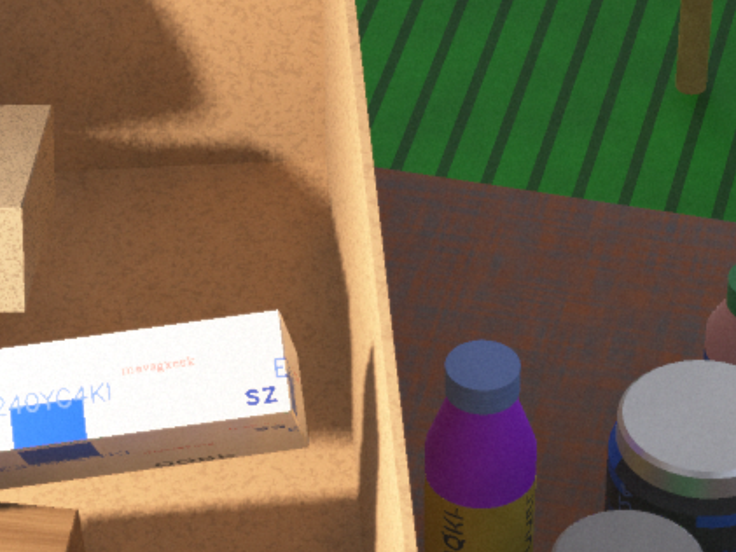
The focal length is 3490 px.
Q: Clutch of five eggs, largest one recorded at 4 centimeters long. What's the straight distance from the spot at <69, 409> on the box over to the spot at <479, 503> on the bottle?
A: 19 centimeters
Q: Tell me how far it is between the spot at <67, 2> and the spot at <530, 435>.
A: 37 centimeters
